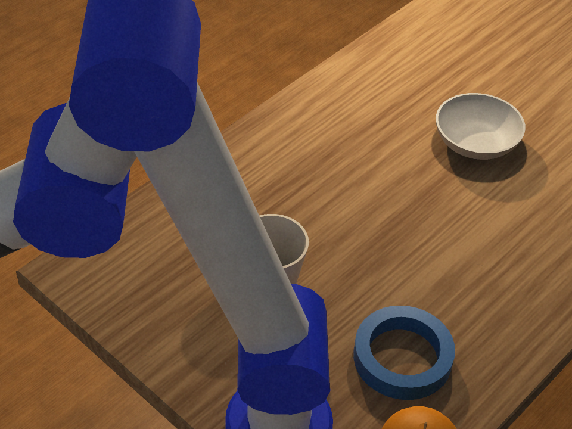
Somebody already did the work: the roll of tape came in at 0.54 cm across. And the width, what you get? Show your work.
0.54 cm can't be right, so I'll go by the picture.
Distance from the camera ~ 111.5 cm
Endpoints: (354, 342), (453, 362)
Apparent size = sqrt((453 - 354)**2 + (362 - 342)**2) = 101 px
Focal length ~ 1040 px
Real size = distance from the camera * apparent size / focal length = 111.5 * 101 / 1040 = 10.8 cm
